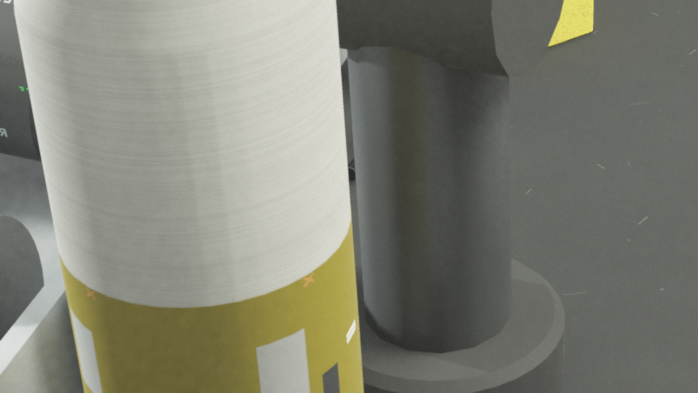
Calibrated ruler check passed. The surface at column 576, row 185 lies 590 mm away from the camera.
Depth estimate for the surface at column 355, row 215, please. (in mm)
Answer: 582 mm
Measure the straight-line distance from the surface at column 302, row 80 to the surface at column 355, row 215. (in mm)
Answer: 262 mm
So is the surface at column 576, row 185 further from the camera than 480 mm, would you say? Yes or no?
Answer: yes
